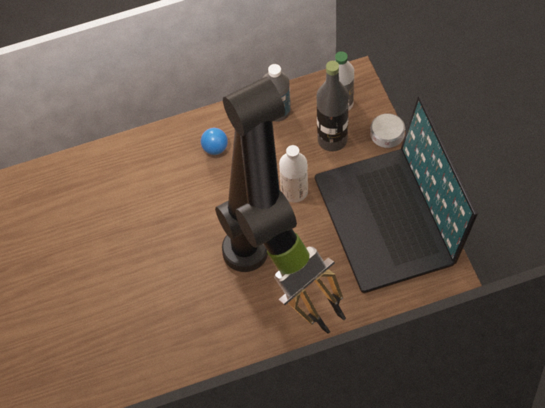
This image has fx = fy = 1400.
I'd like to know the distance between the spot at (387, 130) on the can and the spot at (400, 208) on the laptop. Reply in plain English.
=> Just about 0.21 meters.
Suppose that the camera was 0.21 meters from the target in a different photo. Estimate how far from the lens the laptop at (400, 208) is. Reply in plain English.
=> I'd say 3.35 meters.
